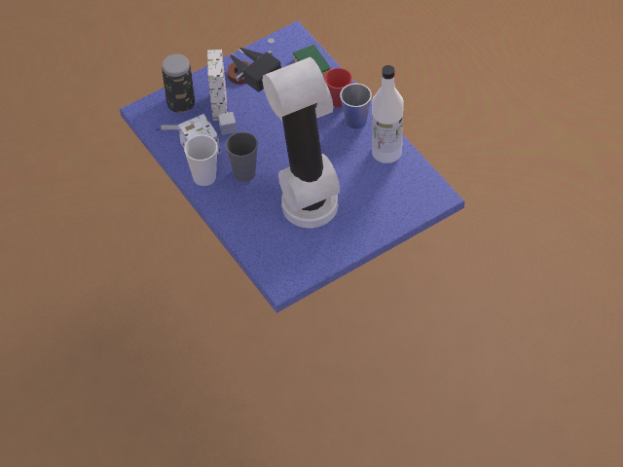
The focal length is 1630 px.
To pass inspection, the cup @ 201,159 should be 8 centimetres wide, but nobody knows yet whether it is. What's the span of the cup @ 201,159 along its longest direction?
12 centimetres

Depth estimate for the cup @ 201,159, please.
402 centimetres

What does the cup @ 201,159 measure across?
7 centimetres

